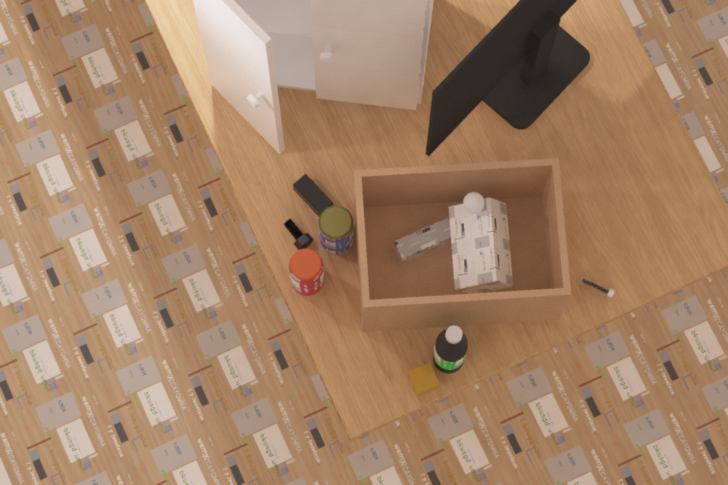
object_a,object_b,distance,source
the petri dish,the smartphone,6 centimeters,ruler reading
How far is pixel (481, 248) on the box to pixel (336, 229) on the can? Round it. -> 27 centimeters
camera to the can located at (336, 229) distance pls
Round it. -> 379 centimeters
